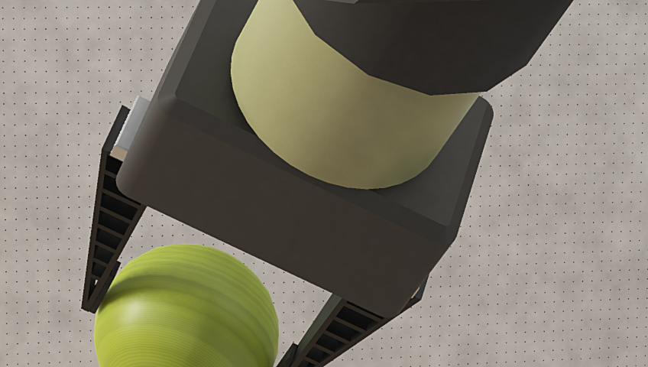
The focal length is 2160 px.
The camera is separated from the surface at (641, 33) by 287cm.
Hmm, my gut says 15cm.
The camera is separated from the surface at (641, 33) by 287cm.
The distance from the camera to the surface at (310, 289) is 281cm.
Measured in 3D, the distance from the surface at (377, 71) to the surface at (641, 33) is 238cm.
